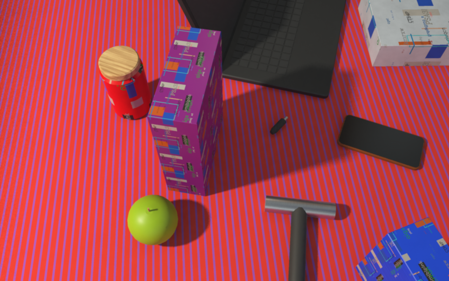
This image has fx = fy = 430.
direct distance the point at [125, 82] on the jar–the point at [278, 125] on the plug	28 cm.
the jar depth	70 cm.
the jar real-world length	14 cm.
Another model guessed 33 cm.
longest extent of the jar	14 cm.
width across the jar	7 cm.
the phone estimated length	14 cm.
